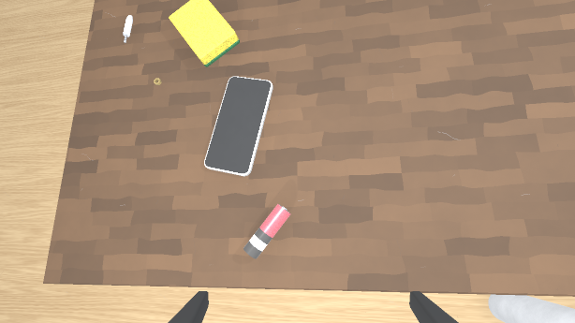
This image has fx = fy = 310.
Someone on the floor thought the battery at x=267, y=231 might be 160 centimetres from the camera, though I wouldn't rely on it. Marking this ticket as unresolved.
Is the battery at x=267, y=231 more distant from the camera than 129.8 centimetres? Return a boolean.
false

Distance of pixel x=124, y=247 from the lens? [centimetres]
I'd say 43 centimetres.

